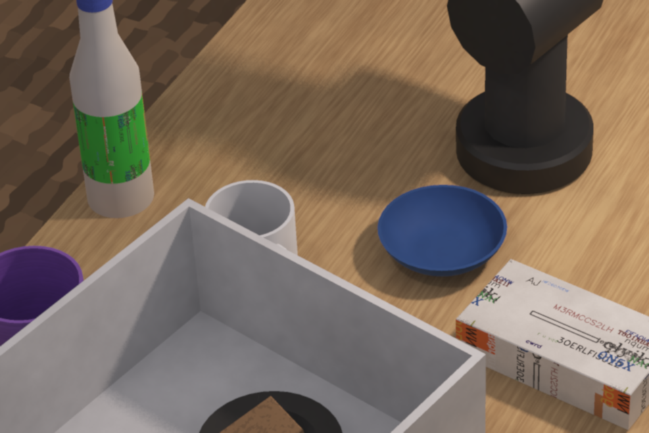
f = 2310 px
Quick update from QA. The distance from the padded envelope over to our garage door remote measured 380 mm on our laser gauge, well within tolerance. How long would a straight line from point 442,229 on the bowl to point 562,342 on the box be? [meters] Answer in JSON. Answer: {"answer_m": 0.21}
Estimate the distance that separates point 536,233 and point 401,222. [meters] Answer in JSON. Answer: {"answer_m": 0.12}
